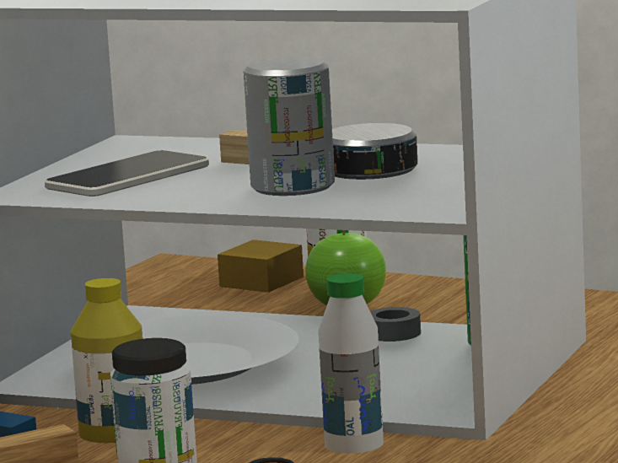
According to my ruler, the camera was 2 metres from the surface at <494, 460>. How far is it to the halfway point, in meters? 1 metre
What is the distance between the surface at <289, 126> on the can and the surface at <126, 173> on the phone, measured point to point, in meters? About 0.18 metres
